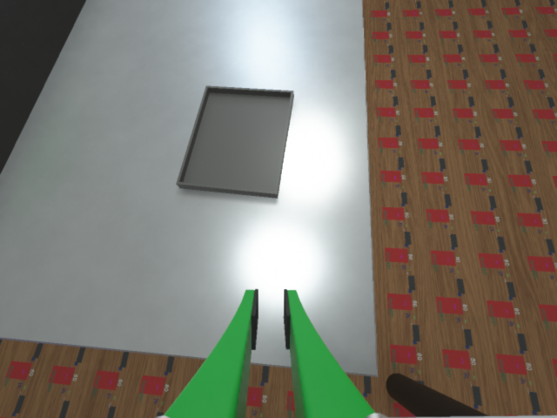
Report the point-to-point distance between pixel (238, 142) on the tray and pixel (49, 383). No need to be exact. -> 55 inches
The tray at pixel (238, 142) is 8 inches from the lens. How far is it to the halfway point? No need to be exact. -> 4 inches
